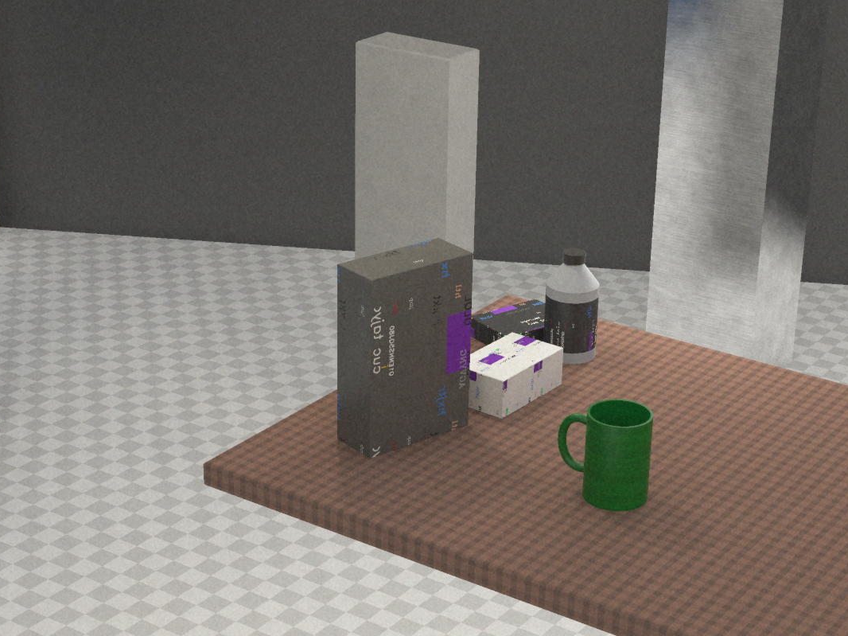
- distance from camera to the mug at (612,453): 6.5 feet
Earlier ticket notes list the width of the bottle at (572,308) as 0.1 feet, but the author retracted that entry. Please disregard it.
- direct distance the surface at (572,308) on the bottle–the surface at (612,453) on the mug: 1.3 feet
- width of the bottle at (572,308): 0.2 feet
